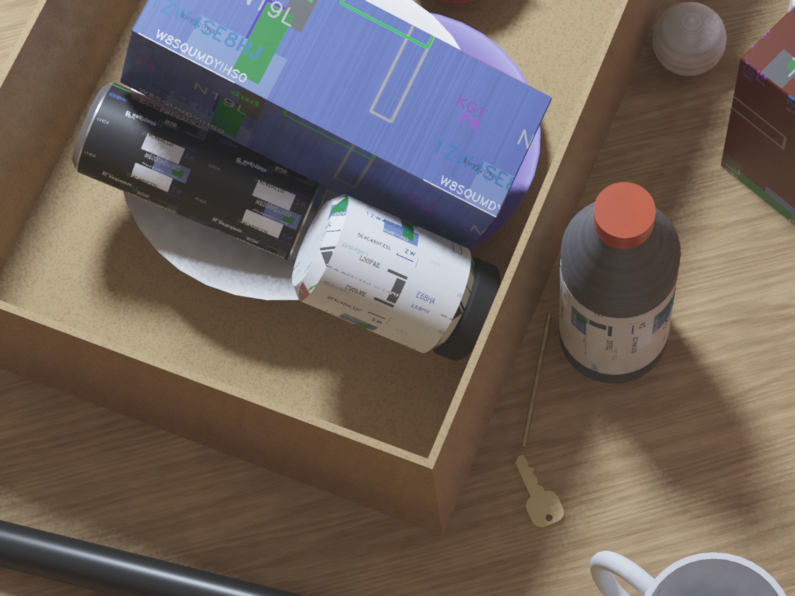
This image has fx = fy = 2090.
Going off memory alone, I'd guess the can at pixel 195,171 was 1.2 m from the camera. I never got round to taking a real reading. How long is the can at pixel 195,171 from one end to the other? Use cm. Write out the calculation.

Distance from the camera ~ 112.2 cm
Opposite edges: (83, 122), (314, 218)
Size in pixels = sqrt((314 - 83)**2 + (218 - 122)**2) = 250 px
Real size = distance from the camera * size in pixels / focal length = 112.2 * 250 / 2090 = 13.4 cm
